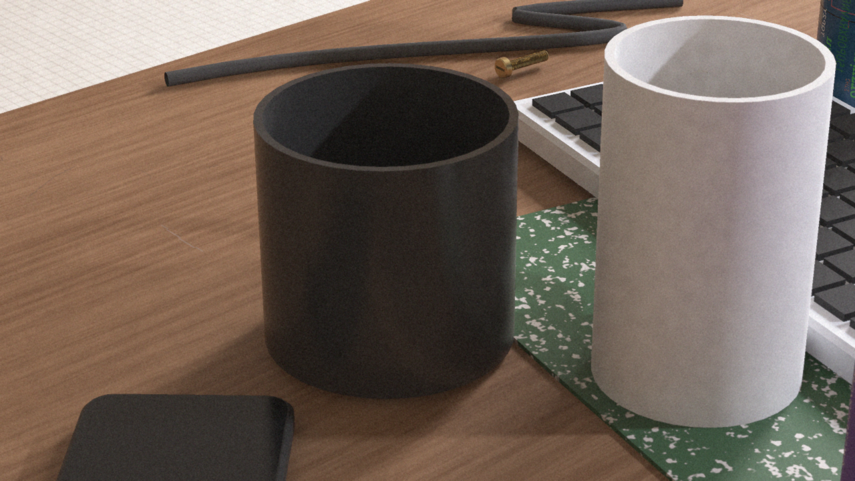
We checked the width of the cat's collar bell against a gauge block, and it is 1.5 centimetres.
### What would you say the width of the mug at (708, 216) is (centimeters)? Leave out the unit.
6.8

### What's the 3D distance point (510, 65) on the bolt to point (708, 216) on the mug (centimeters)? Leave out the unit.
30.2

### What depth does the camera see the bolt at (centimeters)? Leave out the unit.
84

